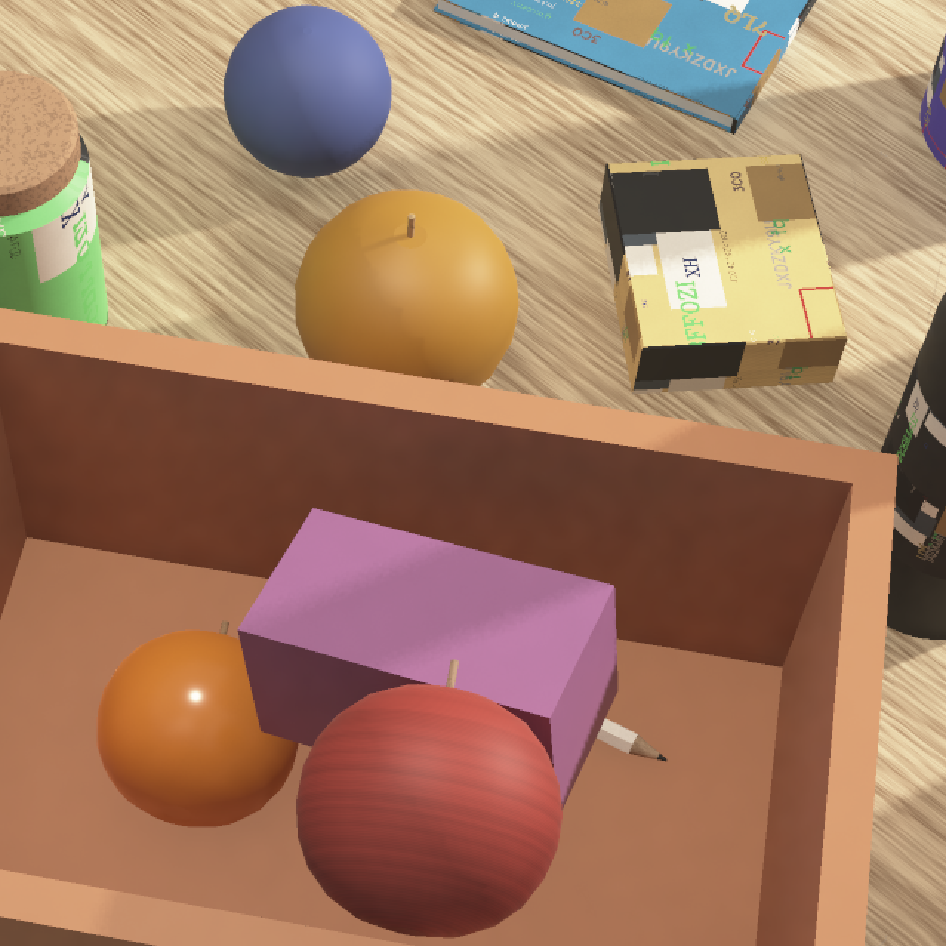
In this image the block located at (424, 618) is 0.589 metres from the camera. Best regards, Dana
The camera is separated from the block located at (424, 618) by 0.589 metres.
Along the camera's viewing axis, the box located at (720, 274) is 0.752 metres out.
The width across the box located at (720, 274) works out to 0.074 metres.
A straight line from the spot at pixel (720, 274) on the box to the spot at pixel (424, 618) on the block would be 0.224 metres long.
